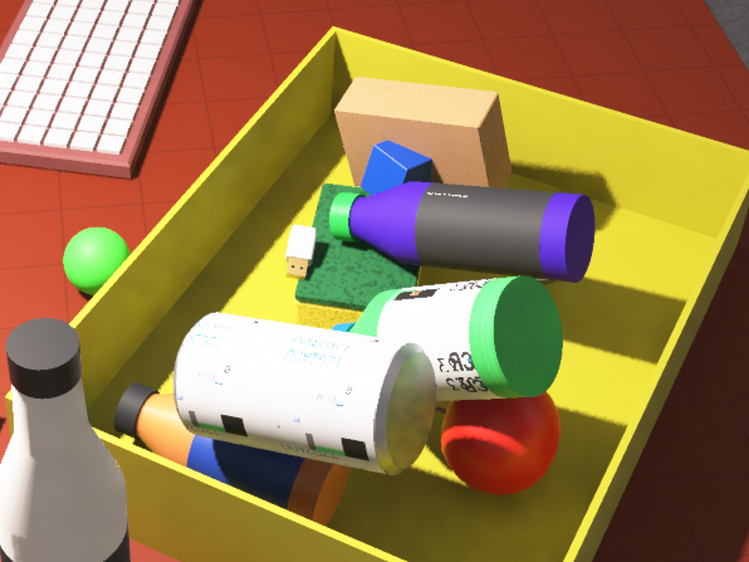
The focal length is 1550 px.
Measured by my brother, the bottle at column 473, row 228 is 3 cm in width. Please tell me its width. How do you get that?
True size = 3.0 cm (given)
No estimate is needed, so the answer is 3.0 cm.
